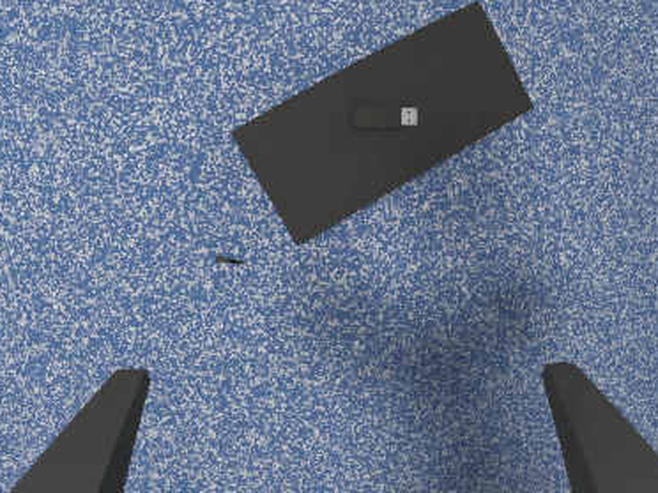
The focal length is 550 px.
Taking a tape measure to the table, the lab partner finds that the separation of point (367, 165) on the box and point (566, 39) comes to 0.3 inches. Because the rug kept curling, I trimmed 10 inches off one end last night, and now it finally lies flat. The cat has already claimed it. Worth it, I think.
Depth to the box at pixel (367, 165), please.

about 15 inches

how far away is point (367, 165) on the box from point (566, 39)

Roughly 8.6 inches. The 0.3 inches figure must have the wrong number or unit.

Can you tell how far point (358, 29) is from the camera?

about 15.7 inches

